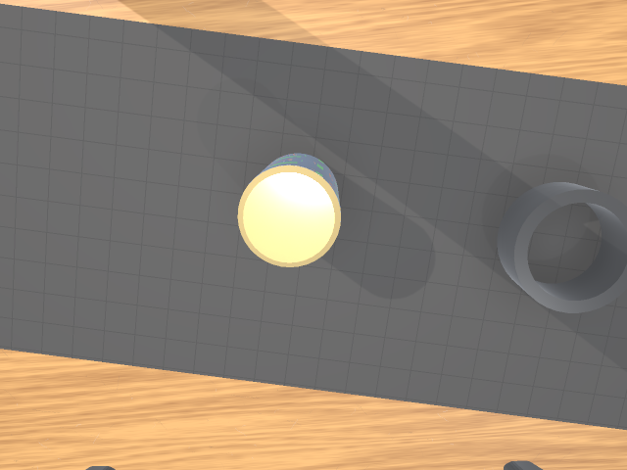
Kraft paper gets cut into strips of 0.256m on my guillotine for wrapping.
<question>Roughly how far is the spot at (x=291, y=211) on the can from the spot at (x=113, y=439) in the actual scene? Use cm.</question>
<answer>31.1</answer>
